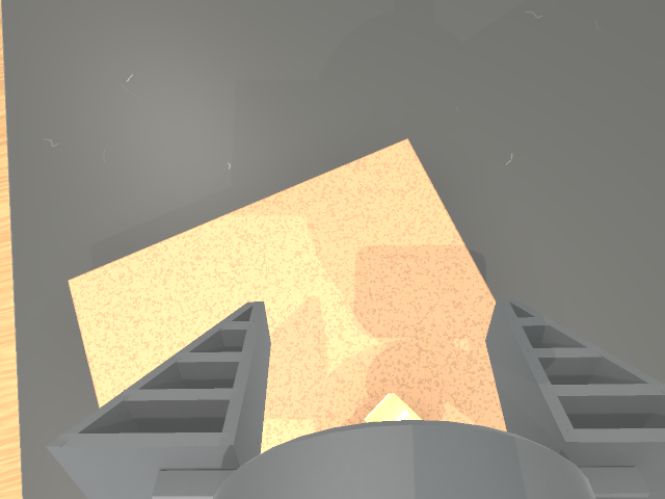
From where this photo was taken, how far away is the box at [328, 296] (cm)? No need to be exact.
22 centimeters

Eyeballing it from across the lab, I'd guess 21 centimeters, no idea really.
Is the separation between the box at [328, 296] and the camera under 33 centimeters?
yes

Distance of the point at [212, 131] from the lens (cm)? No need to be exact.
27 centimeters

